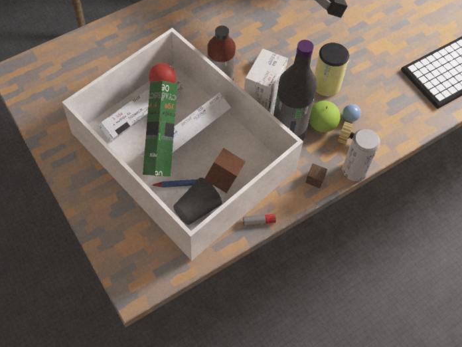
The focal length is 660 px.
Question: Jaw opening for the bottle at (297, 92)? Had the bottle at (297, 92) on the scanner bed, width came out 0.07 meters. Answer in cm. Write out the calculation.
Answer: Physical size = 7.0 cm (from the question)
So the width is 7.0 cm.
